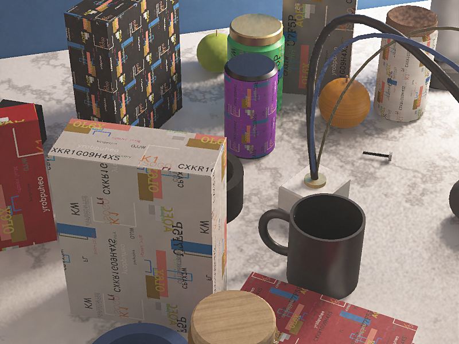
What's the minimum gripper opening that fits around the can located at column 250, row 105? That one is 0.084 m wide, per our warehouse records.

0.084 m

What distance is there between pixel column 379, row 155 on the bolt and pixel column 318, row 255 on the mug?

0.364 m

